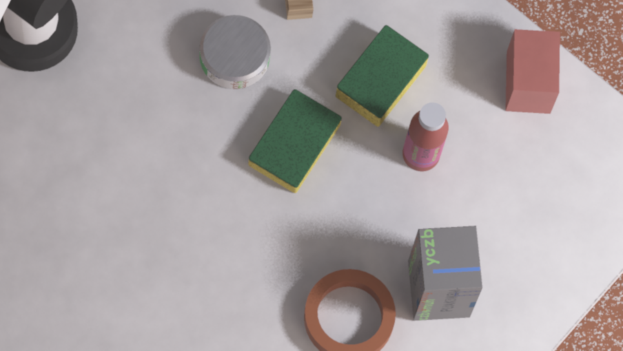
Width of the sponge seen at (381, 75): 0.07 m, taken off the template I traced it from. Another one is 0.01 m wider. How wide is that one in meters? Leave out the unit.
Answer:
0.08
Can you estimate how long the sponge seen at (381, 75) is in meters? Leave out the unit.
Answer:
0.11
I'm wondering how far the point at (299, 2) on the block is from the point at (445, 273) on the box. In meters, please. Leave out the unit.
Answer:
0.42
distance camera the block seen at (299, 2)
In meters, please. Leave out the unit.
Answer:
3.31
